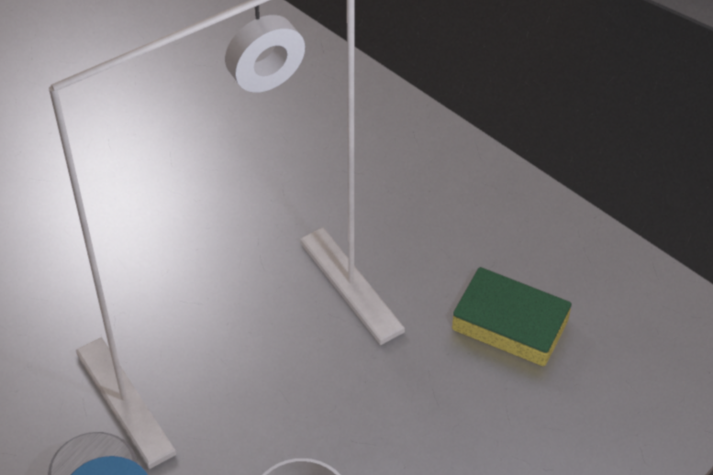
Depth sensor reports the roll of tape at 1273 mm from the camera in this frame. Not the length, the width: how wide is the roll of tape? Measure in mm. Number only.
68
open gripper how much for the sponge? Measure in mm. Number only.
80
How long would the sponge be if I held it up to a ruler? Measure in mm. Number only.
116
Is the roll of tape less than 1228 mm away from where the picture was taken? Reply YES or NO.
NO
